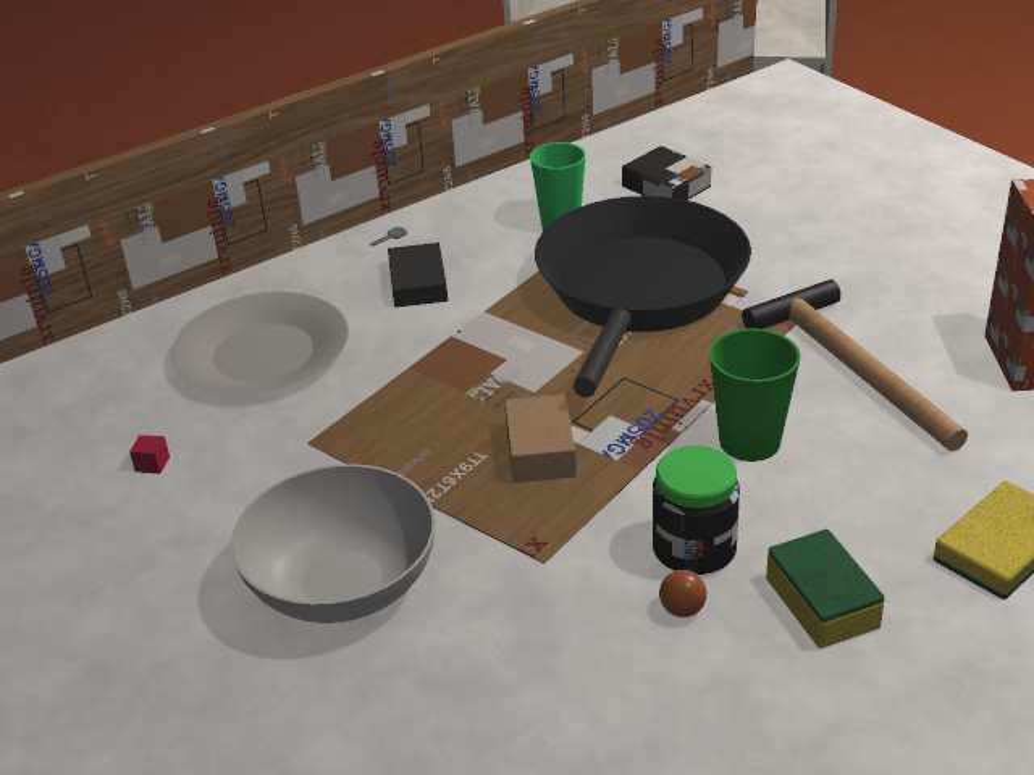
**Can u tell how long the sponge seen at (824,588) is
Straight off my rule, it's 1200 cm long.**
Roughly 9.7 cm. The 1200 cm figure must have the wrong number or unit.

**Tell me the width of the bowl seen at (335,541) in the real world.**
About 17.3 cm.

